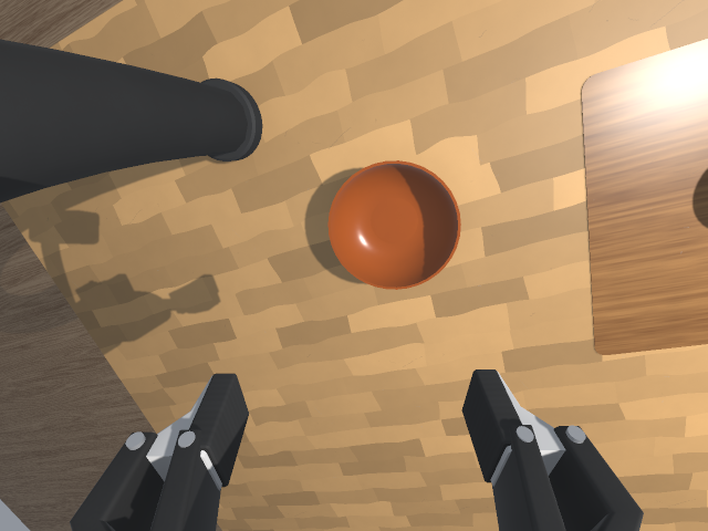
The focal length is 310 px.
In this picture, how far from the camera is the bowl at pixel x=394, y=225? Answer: 39 cm
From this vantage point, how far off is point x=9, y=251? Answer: 167 cm
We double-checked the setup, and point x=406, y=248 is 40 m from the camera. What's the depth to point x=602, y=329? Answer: 40 cm
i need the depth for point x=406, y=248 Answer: That 40 m doesn't fit this picture. I'd estimate 40 cm.
